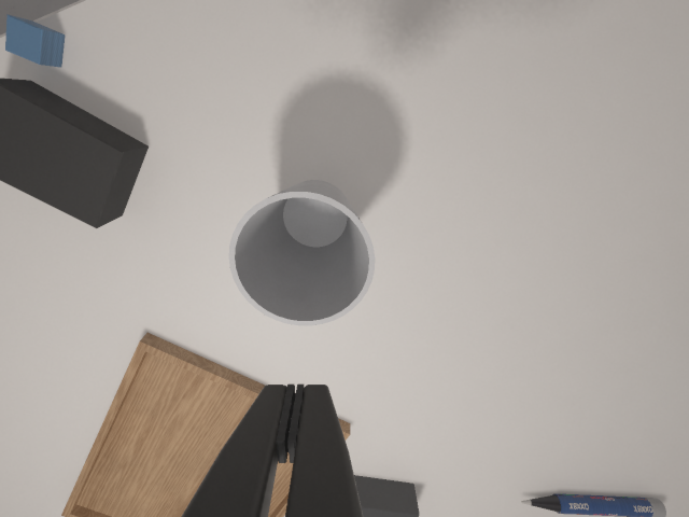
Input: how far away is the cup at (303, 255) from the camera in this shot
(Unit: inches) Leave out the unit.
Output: 10.2
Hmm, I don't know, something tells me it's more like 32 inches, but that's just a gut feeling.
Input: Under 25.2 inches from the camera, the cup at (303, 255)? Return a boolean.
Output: True
